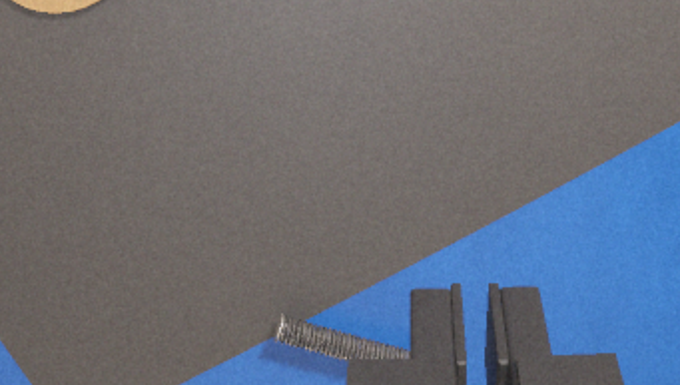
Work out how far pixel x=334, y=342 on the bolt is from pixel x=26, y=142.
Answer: about 193 millimeters
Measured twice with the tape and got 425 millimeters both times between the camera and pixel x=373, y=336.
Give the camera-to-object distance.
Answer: 425 millimeters
